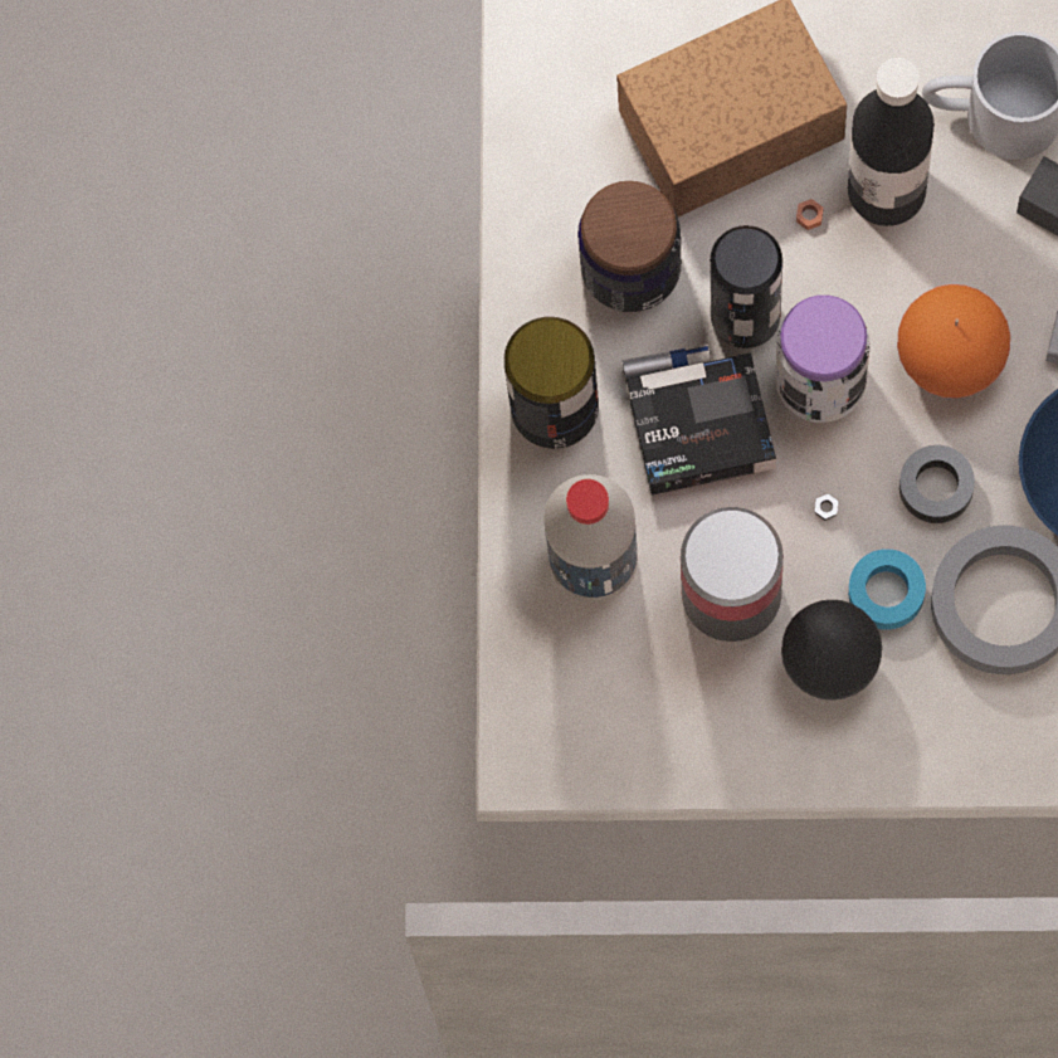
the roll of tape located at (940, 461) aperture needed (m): 0.05
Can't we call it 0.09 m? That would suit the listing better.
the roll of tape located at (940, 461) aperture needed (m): 0.05
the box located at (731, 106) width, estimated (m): 0.15
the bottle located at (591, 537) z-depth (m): 3.31
